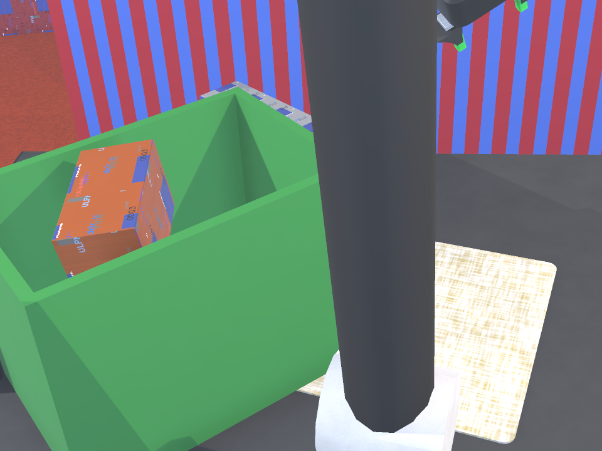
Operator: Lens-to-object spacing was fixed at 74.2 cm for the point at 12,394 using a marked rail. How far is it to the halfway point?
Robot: That would be 37.1 cm.
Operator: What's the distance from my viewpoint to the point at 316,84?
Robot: 35.6 cm.
